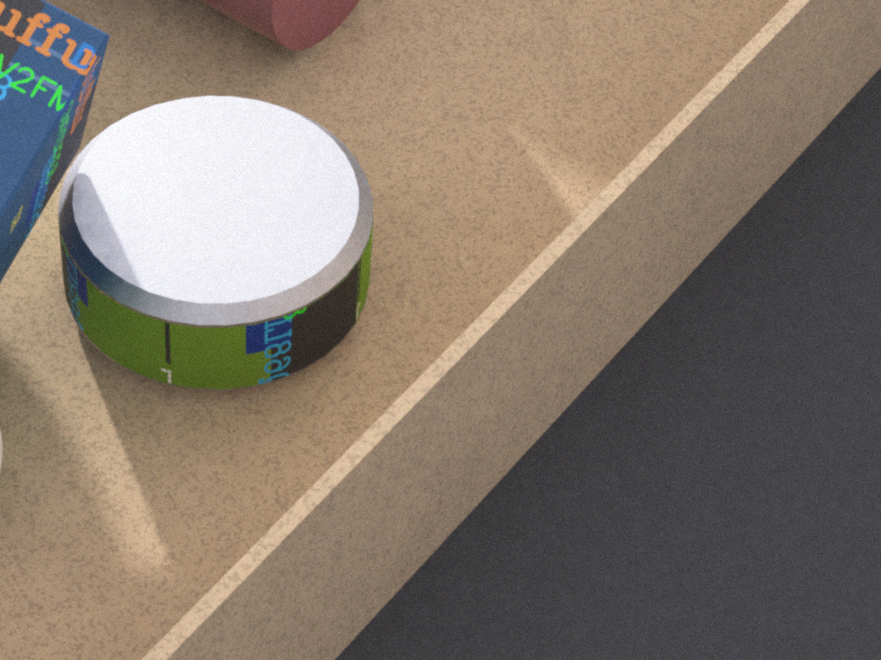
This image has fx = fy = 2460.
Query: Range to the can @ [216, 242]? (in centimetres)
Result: 65 centimeters.
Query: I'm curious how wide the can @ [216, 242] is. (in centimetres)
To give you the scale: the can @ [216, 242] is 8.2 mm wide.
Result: That 8.2 mm doesn't fit this picture. I'd estimate 8.2 centimeters.
